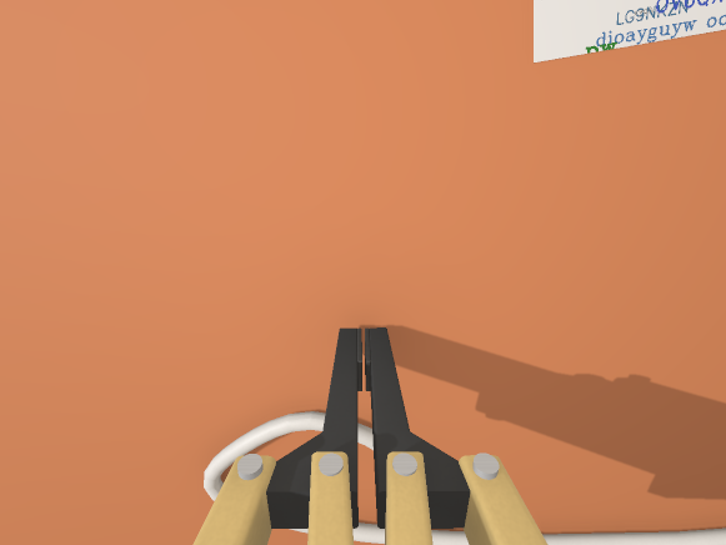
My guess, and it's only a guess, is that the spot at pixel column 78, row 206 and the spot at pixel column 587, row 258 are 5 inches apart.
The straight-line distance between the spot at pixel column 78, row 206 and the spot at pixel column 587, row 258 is 6.1 inches.
